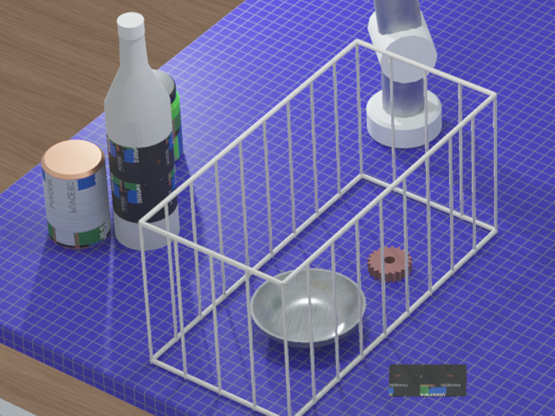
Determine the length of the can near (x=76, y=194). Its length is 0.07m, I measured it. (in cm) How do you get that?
Physical size ≈ 7.0 cm, as given
No estimate is needed, so the answer is 7.0 cm.
